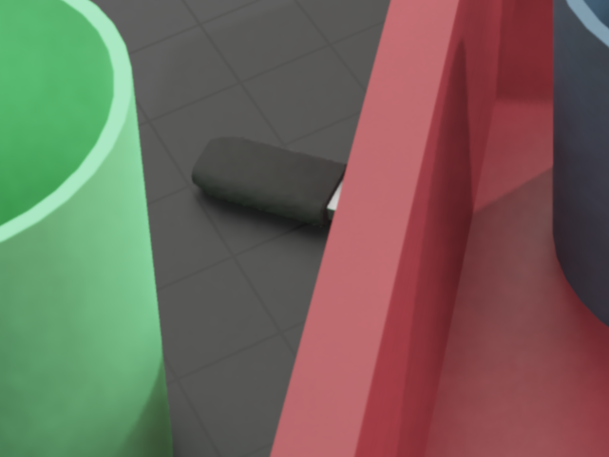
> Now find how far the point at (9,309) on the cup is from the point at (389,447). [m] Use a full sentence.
A straight line from the point at (9,309) on the cup to the point at (389,447) would be 0.078 meters long.
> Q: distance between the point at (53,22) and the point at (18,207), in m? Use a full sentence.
The distance from the point at (53,22) to the point at (18,207) is 0.055 meters.
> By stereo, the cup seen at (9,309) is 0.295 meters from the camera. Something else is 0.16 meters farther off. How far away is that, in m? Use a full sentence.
That would be 0.455 meters.
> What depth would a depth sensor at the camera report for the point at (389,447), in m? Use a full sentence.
The distance between the lens and the point at (389,447) is 0.328 meters.
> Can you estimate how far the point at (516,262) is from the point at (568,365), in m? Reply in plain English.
Straight-line distance, the point at (568,365) to the point at (516,262): 0.031 meters.
